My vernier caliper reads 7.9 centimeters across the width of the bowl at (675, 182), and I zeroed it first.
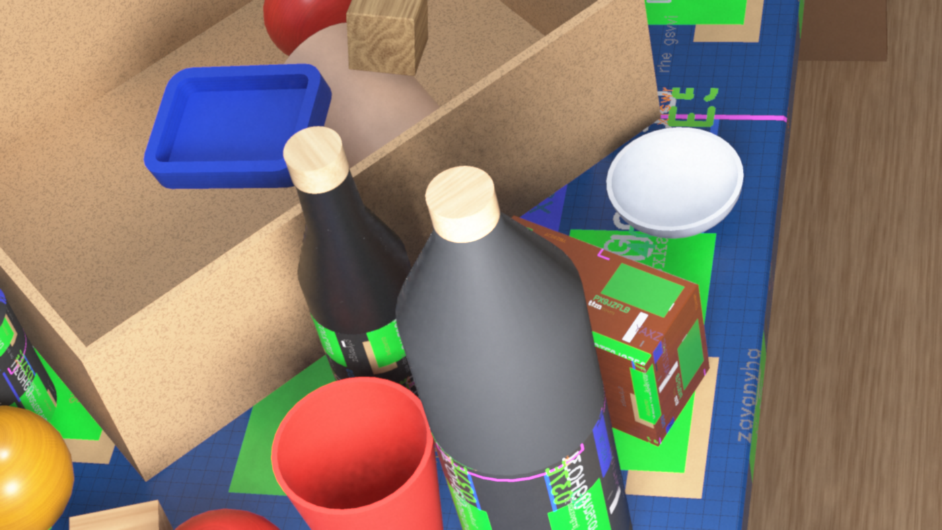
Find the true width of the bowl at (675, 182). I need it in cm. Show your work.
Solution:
True size ≈ 7.9 cm, as given
No estimate is needed, so the answer is 7.9 cm.
